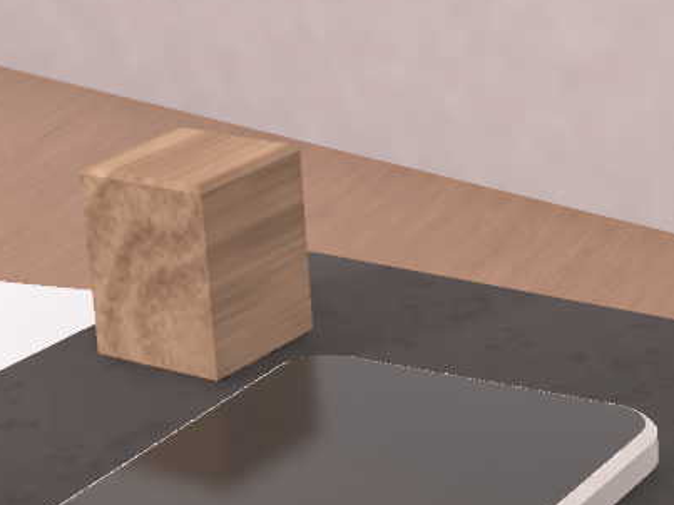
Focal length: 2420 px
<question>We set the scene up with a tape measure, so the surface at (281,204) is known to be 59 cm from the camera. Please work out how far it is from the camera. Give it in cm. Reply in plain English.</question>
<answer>It's 59 cm away.</answer>
